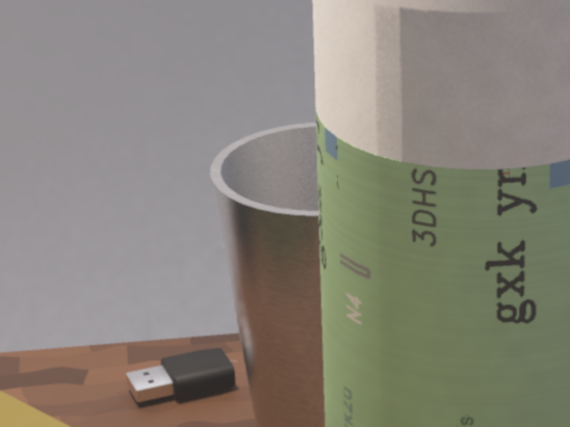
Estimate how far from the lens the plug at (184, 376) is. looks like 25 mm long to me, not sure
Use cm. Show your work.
Real span ≈ 3.3 cm
Edge pixels: (129, 388), (232, 365)
Span in pixels = √((232 − 129)² + (388 − 365)²) = 106 px
Focal length ≈ 2000 px
Depth = focal length × real span / span in pixels = 2000 × 3.3 / 106 = 62.3 cm
